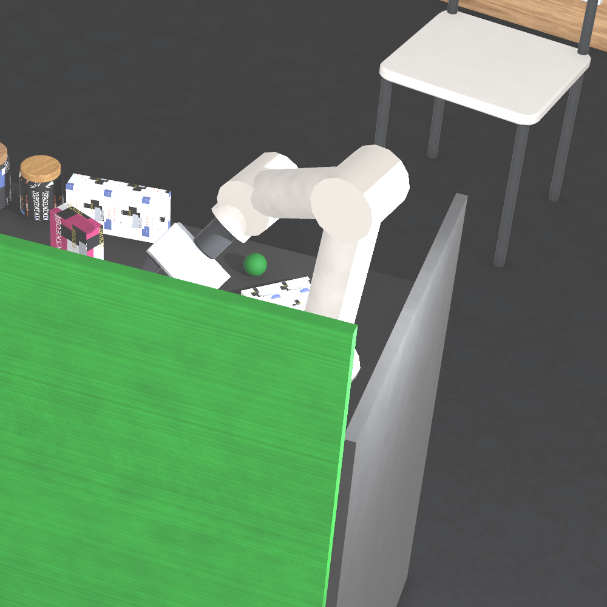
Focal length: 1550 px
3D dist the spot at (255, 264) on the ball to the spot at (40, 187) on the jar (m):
0.4
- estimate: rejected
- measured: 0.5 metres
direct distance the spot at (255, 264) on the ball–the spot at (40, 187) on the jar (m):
0.5
